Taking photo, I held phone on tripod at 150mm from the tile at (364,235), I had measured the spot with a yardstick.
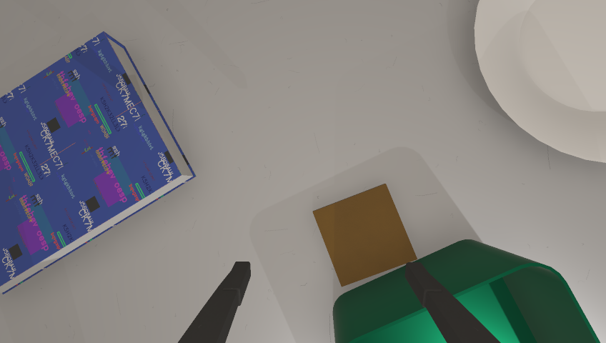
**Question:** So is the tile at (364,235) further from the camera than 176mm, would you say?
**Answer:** no

